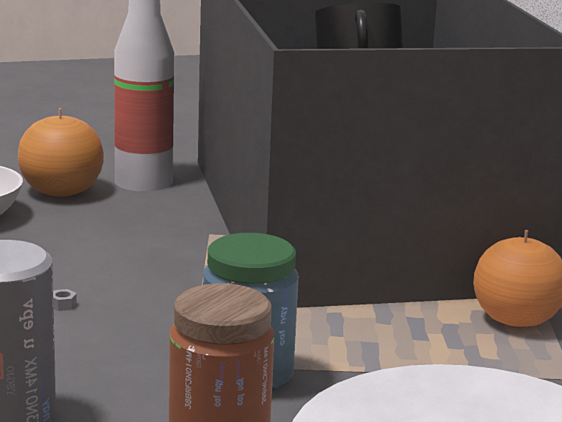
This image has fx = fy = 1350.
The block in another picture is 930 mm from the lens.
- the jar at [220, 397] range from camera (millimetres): 778
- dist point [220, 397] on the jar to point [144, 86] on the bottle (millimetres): 616
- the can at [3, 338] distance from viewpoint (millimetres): 882
